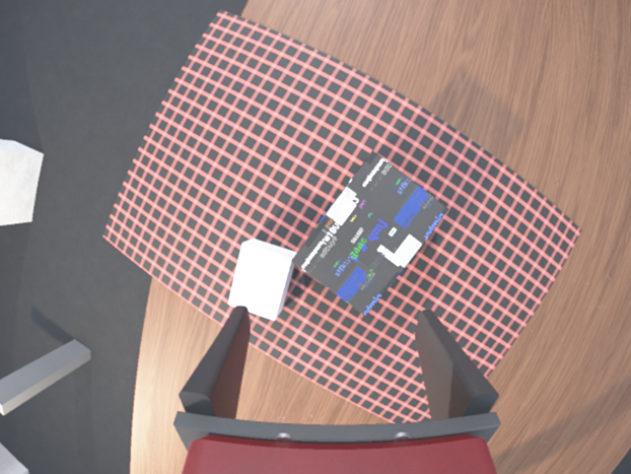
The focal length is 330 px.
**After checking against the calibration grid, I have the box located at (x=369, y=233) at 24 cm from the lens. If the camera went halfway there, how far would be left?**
That would be 12 cm.

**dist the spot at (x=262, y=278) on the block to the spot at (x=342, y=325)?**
I get 8.9 cm.

